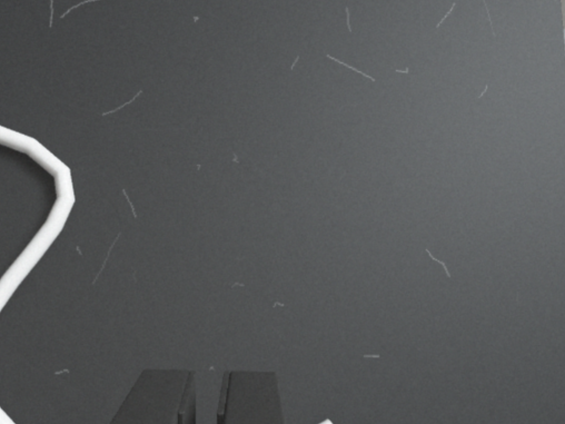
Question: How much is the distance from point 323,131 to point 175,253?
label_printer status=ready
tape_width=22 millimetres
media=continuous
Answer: 87 millimetres

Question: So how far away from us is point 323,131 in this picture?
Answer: 278 millimetres

